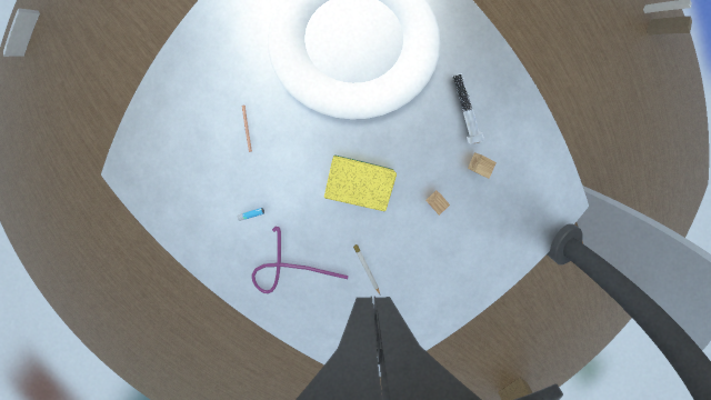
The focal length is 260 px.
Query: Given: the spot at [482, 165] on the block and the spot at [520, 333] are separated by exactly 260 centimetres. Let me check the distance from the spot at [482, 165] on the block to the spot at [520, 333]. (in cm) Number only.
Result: 260
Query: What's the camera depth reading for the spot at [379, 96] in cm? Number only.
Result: 39.6
